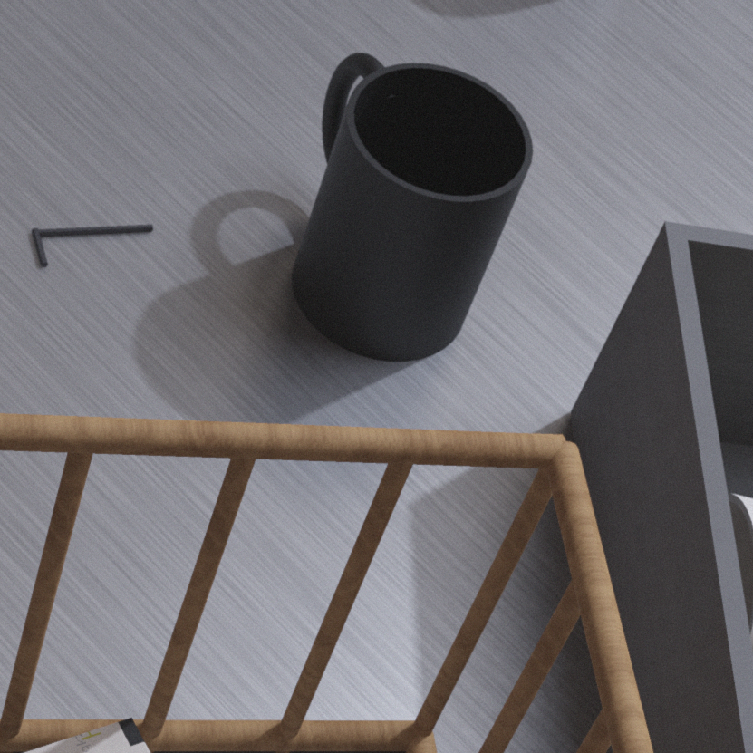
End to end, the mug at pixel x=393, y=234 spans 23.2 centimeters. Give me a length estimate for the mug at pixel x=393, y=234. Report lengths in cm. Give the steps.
Physical size = 23.2 cm, as given
No estimate is needed, so the answer is 23.2 cm.
